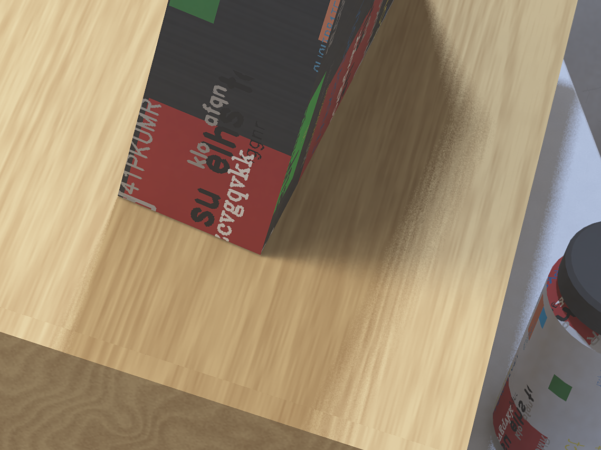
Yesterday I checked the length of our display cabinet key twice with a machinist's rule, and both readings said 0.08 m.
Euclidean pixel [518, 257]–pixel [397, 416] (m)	0.368
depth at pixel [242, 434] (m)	0.998
